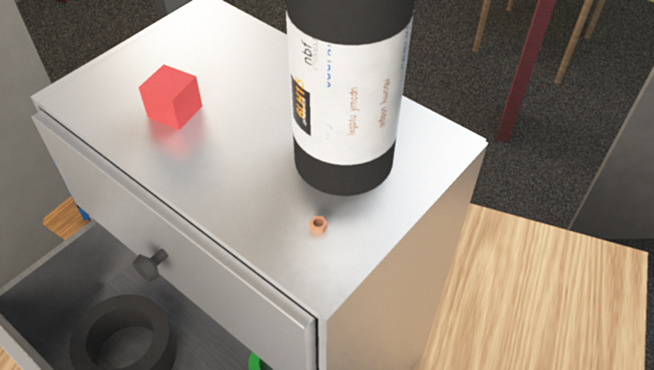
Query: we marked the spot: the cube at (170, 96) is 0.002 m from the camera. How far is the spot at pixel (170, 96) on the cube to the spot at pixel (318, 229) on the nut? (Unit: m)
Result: About 0.181 m, straight-line.
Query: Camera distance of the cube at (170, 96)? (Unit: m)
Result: It looks closer to 0.531 m, so I'd double-check that 0.002 m.
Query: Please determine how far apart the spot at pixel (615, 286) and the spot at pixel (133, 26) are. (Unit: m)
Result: My estimate is 2.445 m.
